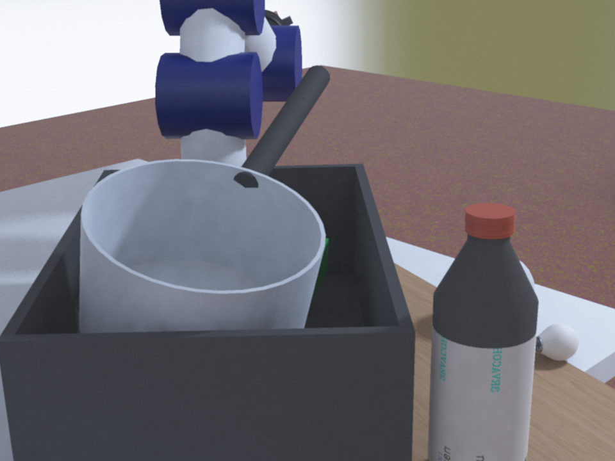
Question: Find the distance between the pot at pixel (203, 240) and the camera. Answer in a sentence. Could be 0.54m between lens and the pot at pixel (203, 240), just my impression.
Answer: The scene depth at the pot at pixel (203, 240) is 0.75m.

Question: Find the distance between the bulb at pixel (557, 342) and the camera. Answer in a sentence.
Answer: The scene depth at the bulb at pixel (557, 342) is 0.78m.

